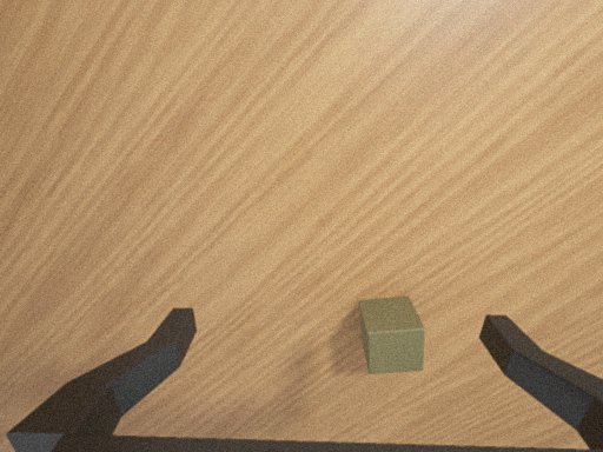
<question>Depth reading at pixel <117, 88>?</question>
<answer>0.186 meters</answer>
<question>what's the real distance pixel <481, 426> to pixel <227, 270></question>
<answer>0.28 meters</answer>
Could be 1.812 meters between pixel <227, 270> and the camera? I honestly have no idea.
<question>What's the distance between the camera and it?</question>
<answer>0.233 meters</answer>
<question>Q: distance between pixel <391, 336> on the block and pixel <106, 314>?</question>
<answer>0.223 meters</answer>
